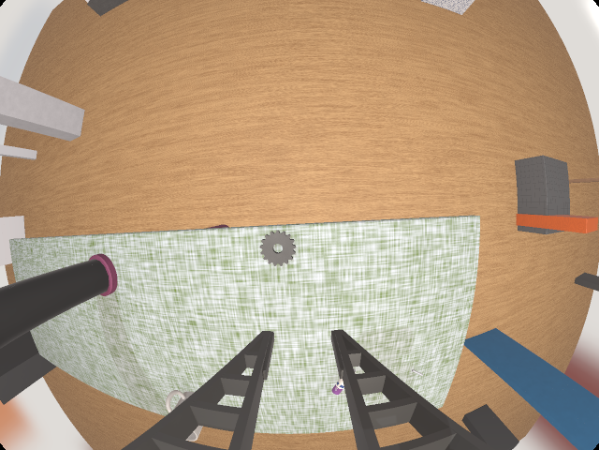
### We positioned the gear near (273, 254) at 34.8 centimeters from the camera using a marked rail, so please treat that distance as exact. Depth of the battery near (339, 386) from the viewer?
Depth: 36 centimeters.

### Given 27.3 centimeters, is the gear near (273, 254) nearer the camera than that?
no

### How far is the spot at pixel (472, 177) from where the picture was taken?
Depth: 119.1 centimeters.

